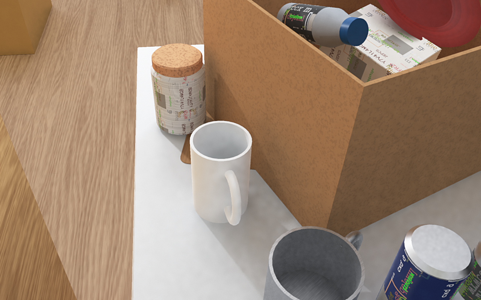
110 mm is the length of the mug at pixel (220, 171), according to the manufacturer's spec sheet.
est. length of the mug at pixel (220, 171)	110 mm
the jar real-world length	117 mm
